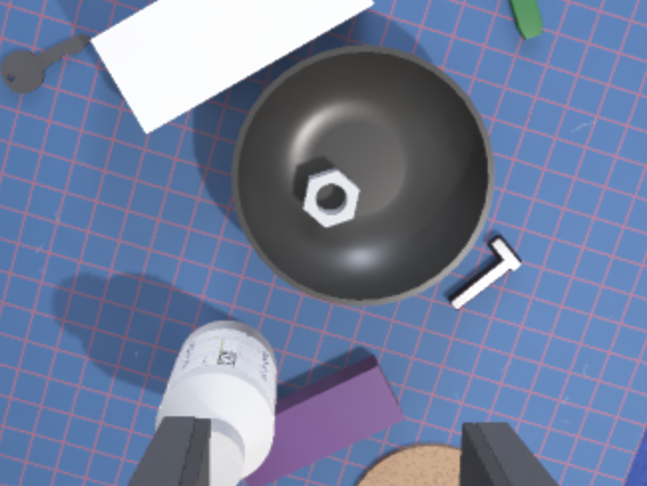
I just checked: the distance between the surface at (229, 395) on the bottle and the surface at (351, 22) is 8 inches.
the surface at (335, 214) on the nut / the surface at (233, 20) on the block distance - 5 inches
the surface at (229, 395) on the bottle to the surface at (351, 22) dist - 8 inches
